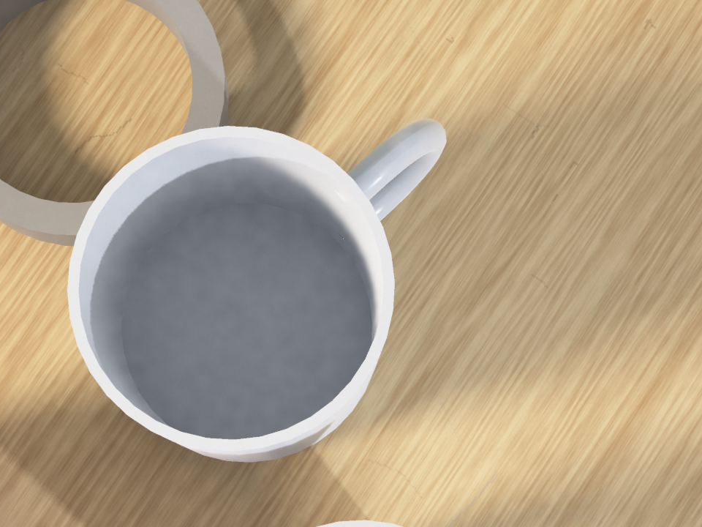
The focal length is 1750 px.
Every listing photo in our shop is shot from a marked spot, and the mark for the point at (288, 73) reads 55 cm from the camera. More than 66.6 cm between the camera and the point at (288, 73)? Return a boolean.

false

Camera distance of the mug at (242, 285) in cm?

roughly 53.6 cm

